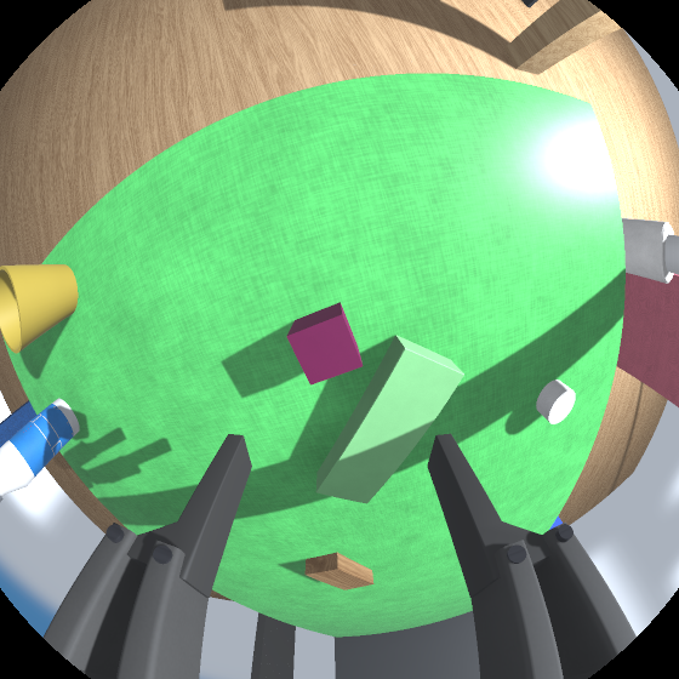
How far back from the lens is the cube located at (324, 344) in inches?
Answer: 5.8 inches.
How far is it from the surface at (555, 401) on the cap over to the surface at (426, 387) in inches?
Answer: 6 inches.
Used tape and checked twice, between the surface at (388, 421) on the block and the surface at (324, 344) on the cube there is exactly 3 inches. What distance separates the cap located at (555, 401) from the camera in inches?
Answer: 7.4 inches.
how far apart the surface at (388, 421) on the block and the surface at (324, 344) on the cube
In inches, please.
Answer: 3 inches.
